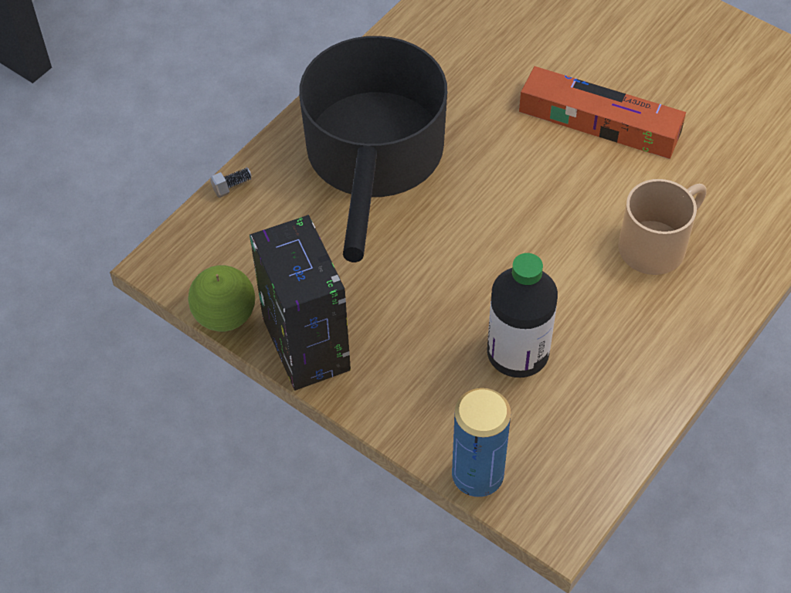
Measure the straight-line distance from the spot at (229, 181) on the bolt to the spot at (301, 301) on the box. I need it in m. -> 0.32 m
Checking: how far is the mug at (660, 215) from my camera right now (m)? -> 1.62 m
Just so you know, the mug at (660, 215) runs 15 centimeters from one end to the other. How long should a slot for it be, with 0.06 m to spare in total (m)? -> 0.21 m
